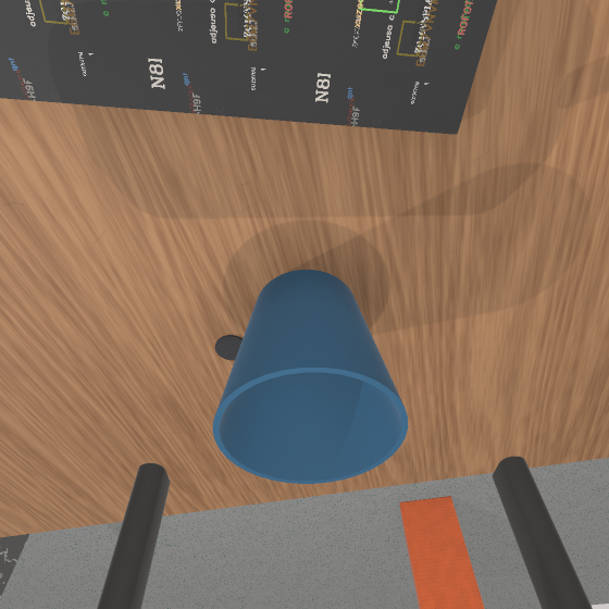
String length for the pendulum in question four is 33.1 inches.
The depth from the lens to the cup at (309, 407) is 9.9 inches.
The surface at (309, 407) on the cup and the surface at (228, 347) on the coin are 2.7 inches apart.
